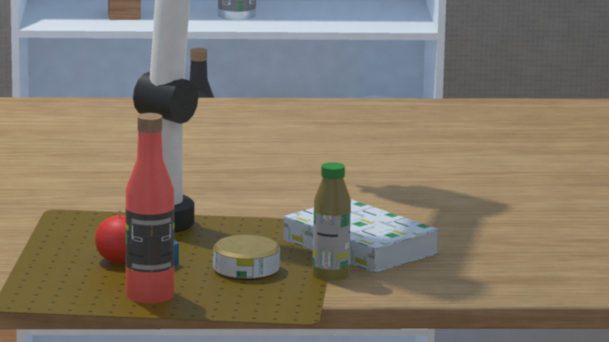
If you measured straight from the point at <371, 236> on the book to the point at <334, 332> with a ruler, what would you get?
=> 4.4 ft.
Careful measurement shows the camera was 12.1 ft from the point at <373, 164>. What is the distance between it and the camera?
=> 12.1 ft.
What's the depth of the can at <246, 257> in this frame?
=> 10.4 ft.
